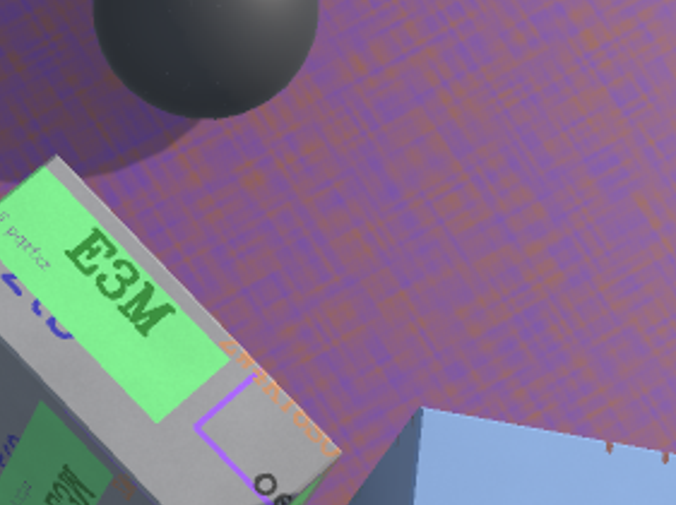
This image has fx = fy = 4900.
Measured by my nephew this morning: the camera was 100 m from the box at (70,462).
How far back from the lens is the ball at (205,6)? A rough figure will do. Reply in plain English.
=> The ball at (205,6) sits about 119 centimetres away.
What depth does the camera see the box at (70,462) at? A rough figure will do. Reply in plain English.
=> It looks closer to 105 centimetres, so I'd double-check that 100 m.
